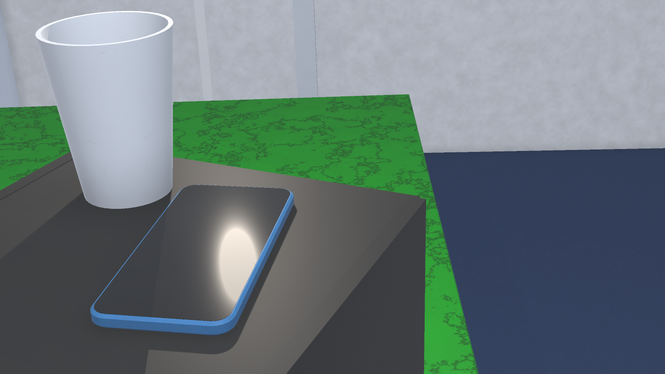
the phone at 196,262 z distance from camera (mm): 489
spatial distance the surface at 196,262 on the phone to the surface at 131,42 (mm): 138
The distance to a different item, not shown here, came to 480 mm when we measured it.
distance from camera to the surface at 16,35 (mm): 3715
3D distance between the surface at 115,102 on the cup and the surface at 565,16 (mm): 3326
